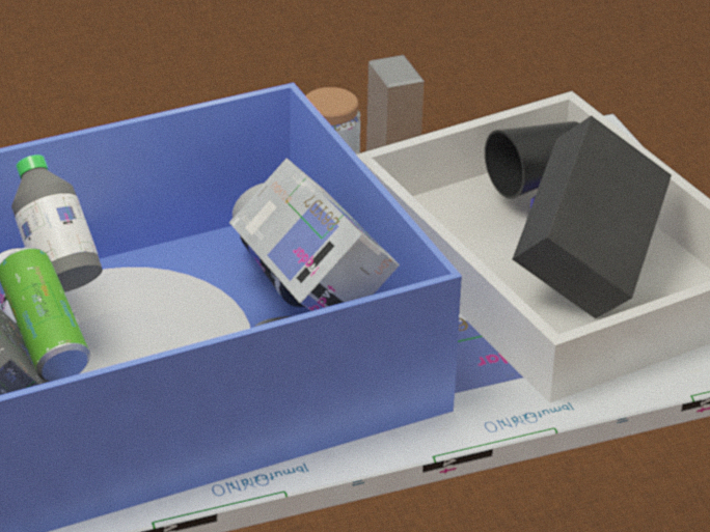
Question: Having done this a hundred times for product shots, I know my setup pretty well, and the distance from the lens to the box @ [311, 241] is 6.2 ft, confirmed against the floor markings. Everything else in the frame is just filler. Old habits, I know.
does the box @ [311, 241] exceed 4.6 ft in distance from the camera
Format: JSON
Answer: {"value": true}

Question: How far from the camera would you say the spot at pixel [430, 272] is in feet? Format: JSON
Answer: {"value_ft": 6.3}

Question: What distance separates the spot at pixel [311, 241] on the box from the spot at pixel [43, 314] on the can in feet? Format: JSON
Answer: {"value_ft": 0.9}

